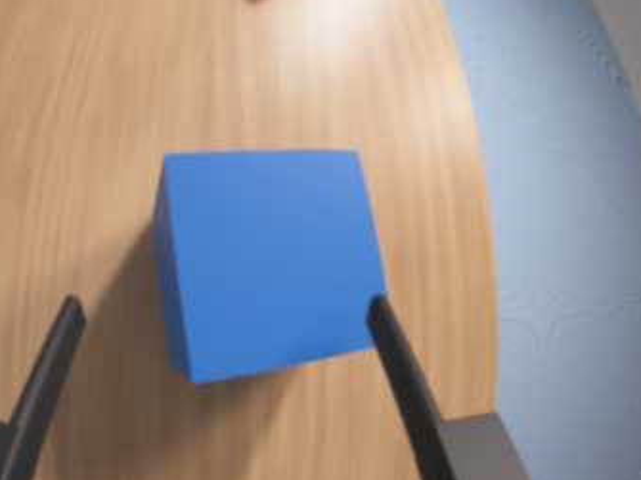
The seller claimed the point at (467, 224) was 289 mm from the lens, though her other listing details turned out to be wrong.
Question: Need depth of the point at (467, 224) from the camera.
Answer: The depth is 222 mm.

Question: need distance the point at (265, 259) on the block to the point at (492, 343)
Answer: It comes to 166 mm.

